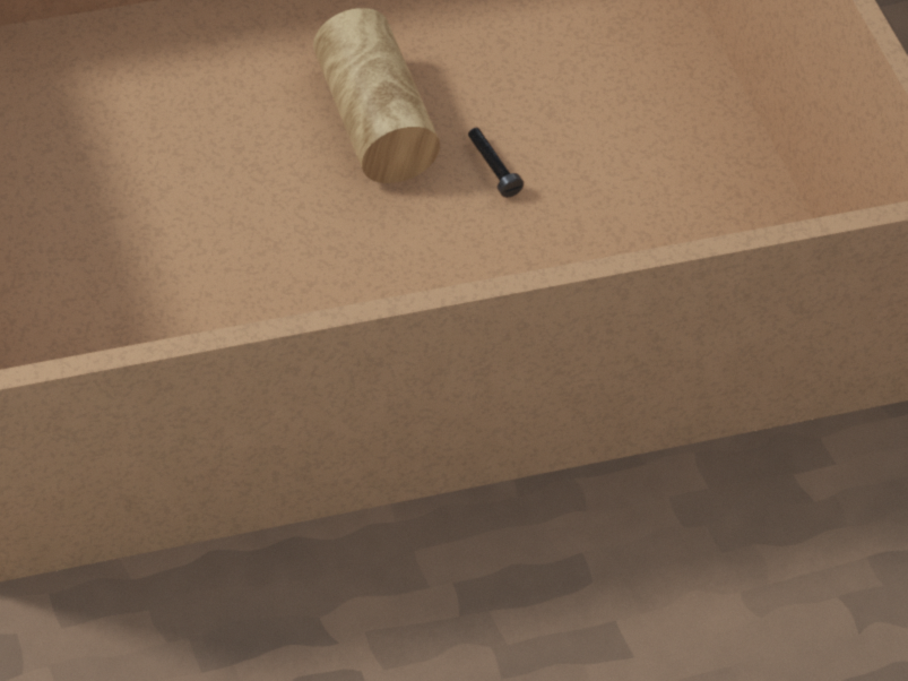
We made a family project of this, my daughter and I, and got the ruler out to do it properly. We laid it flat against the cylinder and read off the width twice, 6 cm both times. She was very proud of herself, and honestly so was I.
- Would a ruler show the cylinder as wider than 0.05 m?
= yes
